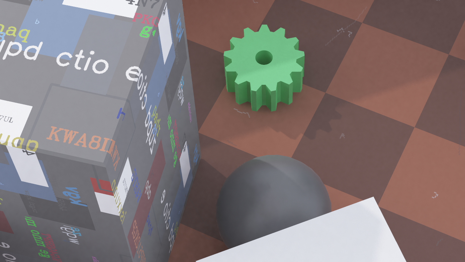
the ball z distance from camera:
351 millimetres
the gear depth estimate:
407 millimetres
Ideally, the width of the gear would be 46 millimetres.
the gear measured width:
30 millimetres
